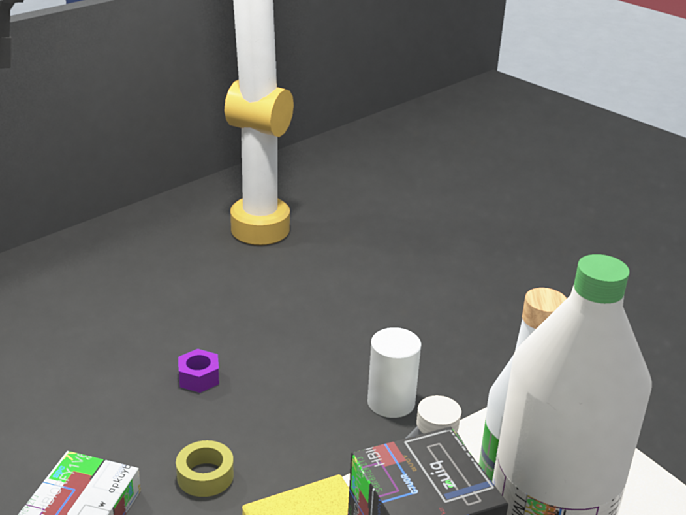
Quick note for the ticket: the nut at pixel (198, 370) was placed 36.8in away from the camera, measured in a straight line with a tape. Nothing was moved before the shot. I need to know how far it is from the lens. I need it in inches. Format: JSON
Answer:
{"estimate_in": 36.8}
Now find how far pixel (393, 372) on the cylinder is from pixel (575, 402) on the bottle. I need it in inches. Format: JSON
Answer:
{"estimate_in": 12.8}
